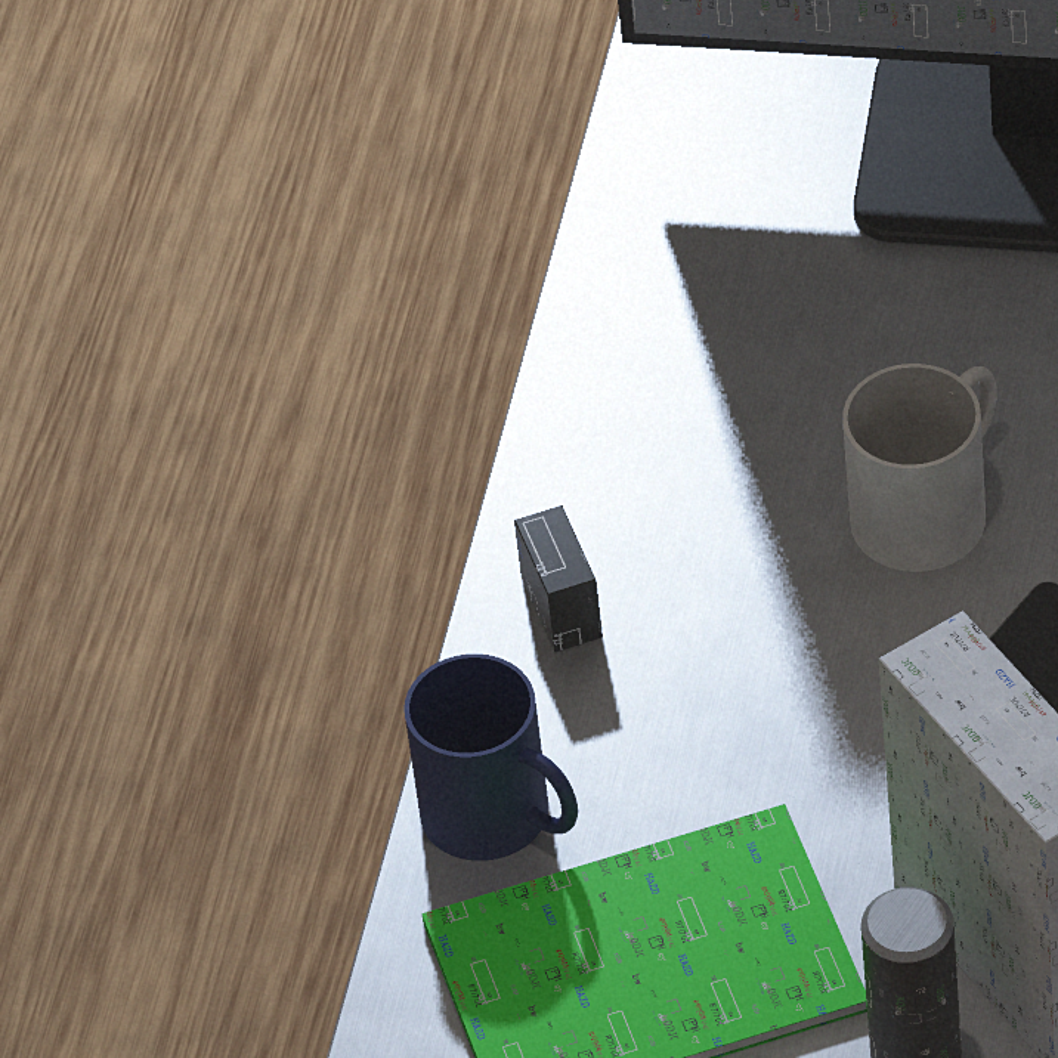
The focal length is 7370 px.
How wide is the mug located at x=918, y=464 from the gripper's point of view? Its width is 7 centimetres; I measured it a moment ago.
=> 7 centimetres
